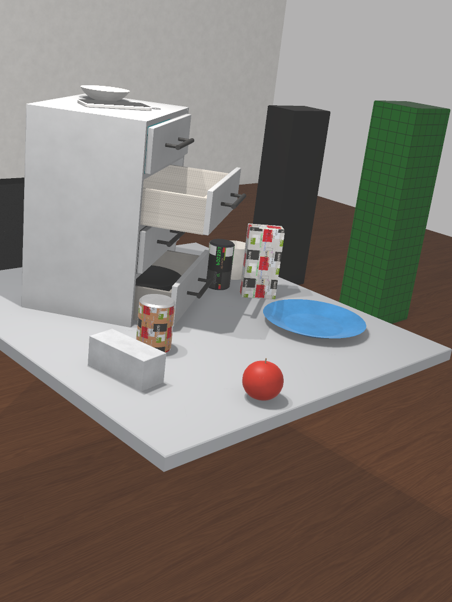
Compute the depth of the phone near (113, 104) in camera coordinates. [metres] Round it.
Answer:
The phone near (113, 104) is at a depth of 1.7 metres.
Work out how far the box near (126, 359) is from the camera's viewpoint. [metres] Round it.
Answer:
The depth at the box near (126, 359) is 1.4 metres.
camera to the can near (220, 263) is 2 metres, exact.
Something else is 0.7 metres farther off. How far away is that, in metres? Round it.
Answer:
That comes to 2.7 metres.
